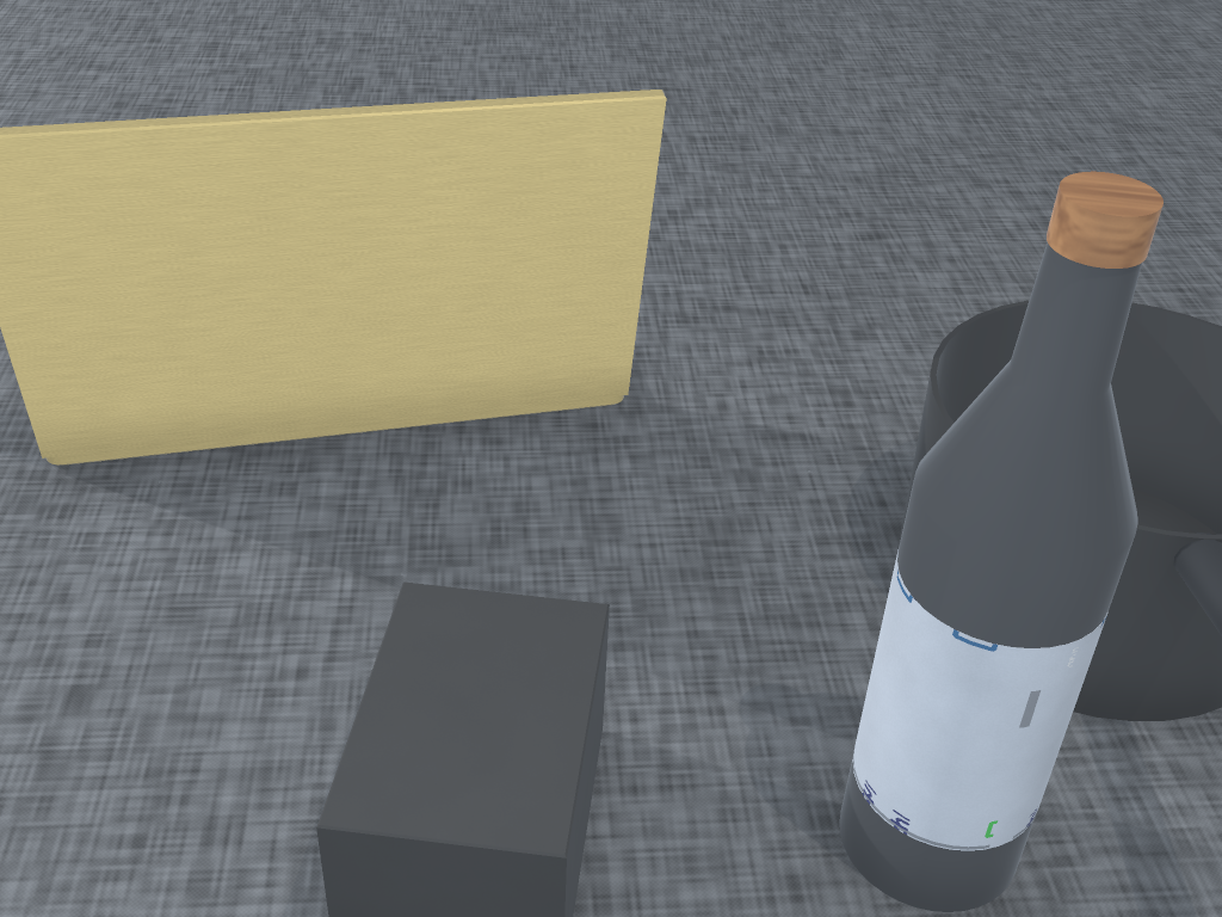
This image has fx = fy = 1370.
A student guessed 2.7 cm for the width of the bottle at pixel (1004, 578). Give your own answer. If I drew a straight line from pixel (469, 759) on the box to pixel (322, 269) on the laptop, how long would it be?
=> Roughly 30.5 cm
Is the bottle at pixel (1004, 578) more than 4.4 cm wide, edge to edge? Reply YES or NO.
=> YES
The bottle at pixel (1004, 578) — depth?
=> Roughly 45.1 cm
